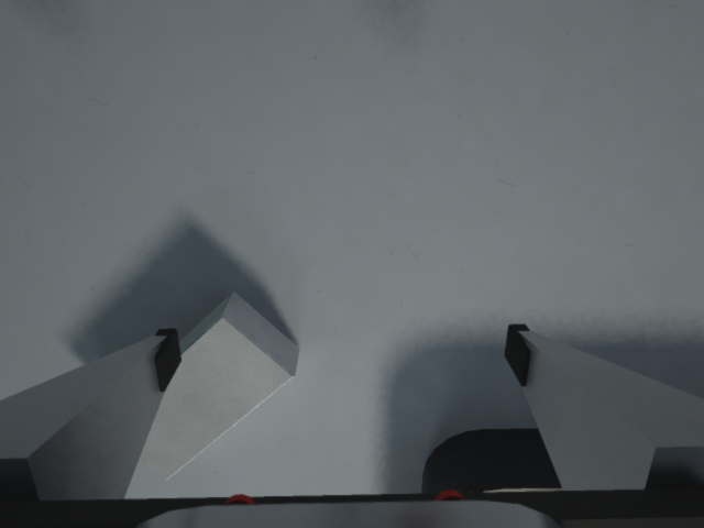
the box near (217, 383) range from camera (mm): 207
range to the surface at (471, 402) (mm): 239
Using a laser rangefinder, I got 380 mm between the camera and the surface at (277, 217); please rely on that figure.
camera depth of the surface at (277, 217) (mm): 380
